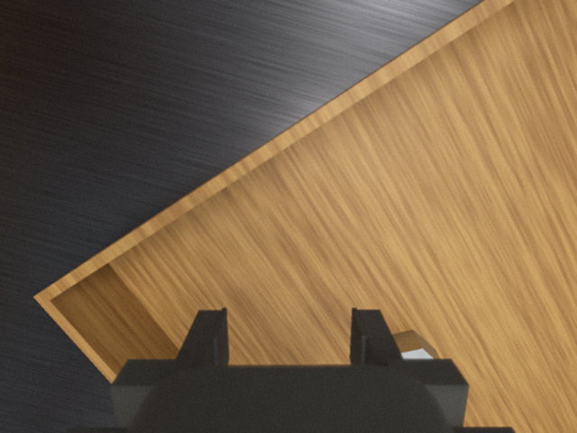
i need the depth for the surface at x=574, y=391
around 205 millimeters

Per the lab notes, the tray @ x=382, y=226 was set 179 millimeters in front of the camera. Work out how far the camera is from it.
179 millimeters

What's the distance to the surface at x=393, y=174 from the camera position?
around 171 millimeters

